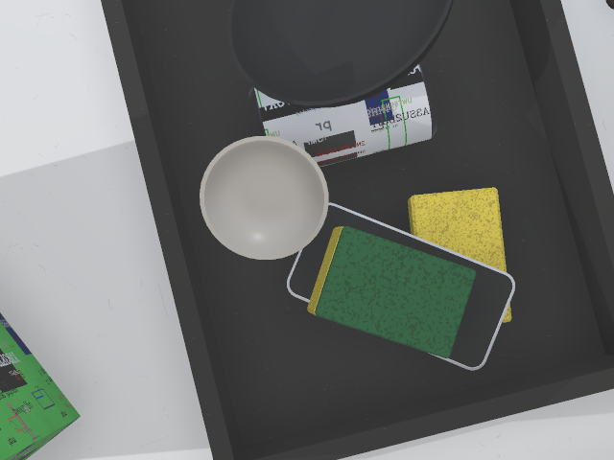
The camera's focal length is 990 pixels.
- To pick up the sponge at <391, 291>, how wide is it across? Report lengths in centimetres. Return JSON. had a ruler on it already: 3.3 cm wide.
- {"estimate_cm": 3.3}
